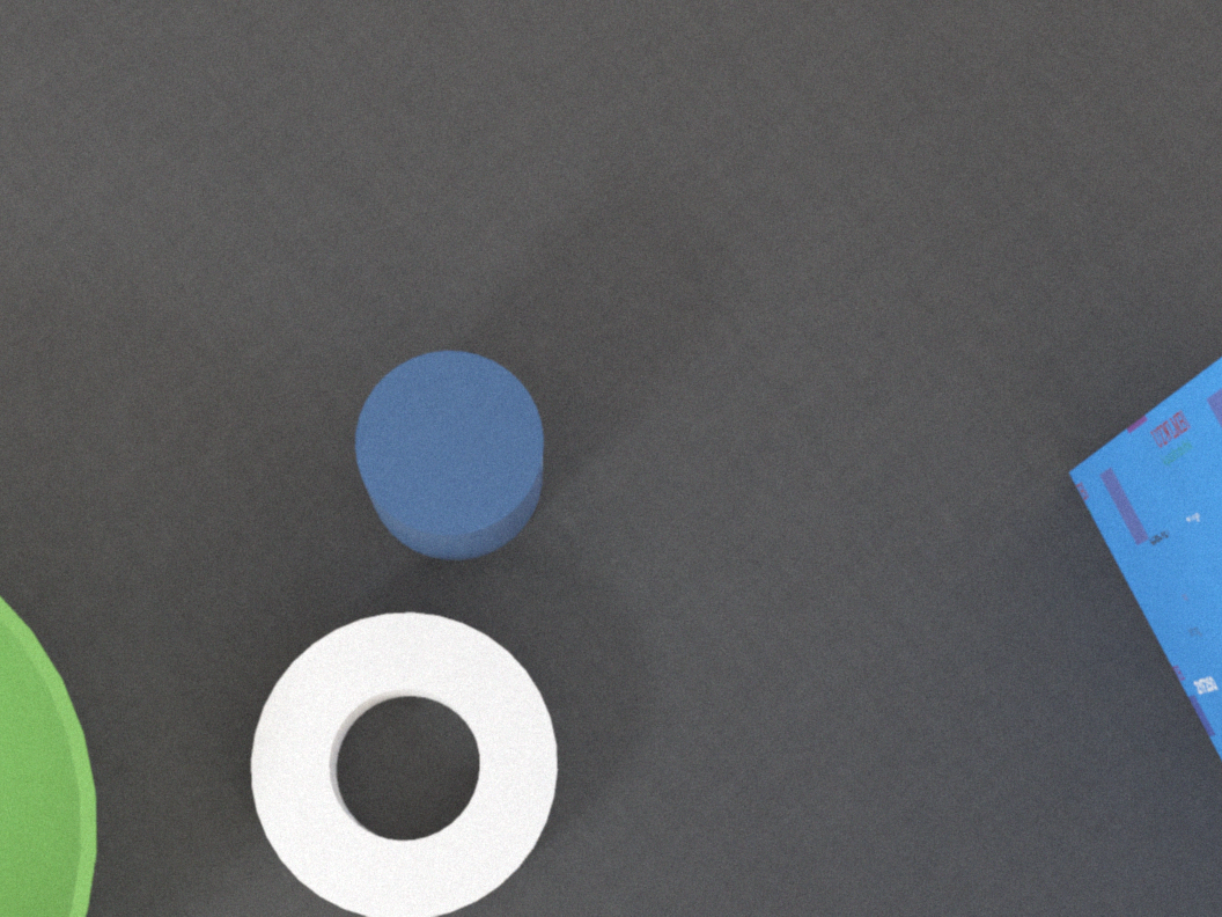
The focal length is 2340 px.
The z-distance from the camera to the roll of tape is 19in.
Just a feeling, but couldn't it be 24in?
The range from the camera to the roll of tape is 19in.
